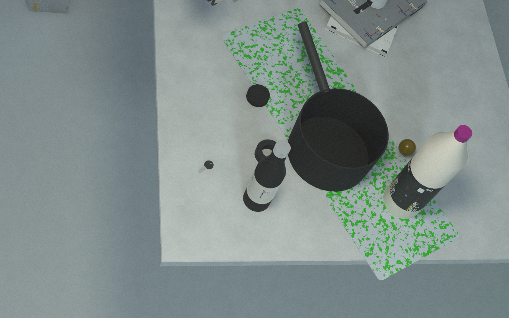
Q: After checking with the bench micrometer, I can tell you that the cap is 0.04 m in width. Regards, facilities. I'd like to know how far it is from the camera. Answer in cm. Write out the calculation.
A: Actual size: about 4.0 cm (from the question)
Endpoints: (247, 92), (268, 99)
Apparent size = sqrt((268 - 247)^2 + (99 - 92)^2) = 22 px
Focal length: about 740 px
Distance = focal length * actual size / apparent size = 740 * 4.0 / 22 = 134.5 cm
